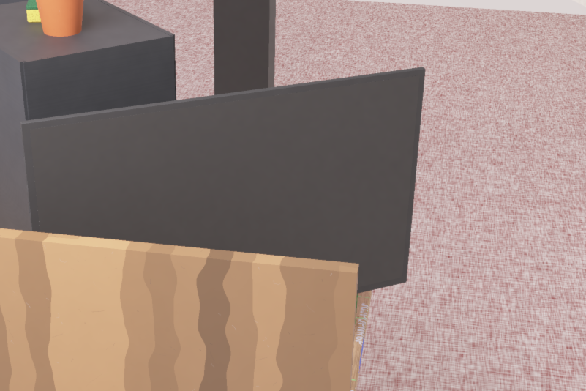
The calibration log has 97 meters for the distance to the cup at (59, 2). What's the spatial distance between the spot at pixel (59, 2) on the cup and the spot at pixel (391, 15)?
4.62 meters

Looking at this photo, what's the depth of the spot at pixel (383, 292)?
3 meters

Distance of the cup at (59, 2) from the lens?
It looks closer to 1.36 meters, so I'd double-check that 97 meters.

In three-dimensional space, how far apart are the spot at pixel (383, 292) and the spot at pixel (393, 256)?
1.53 meters

